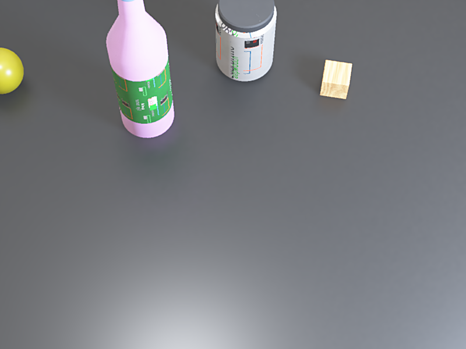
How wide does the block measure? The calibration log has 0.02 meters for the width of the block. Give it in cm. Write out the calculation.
Real size = 2.0 cm, as given
No estimate is needed, so the answer is 2.0 cm.
